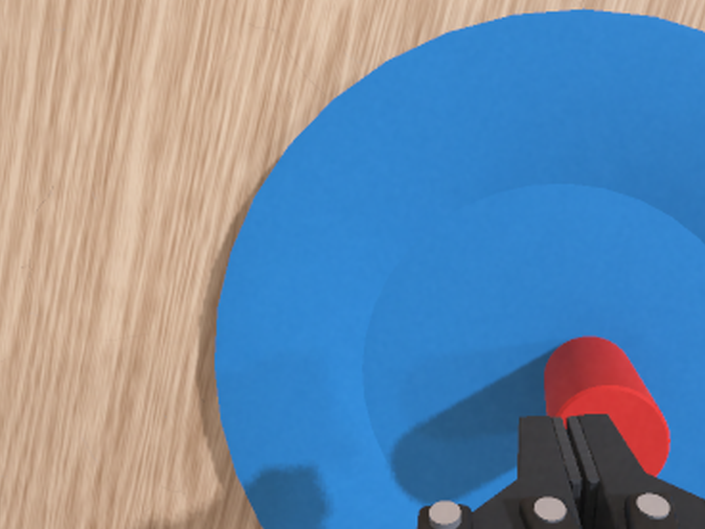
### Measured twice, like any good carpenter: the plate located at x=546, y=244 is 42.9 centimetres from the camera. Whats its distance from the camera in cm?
The distance from the camera to the plate located at x=546, y=244 is 42.9 centimeters.

